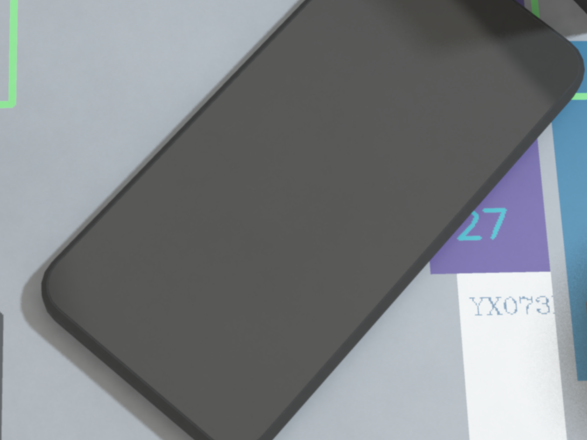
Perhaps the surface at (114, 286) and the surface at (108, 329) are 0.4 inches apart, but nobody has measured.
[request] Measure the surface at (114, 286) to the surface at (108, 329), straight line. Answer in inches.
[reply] 0.5 inches
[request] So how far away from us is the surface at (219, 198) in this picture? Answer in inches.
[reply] 18.9 inches
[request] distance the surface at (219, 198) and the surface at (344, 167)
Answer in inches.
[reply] 1.4 inches
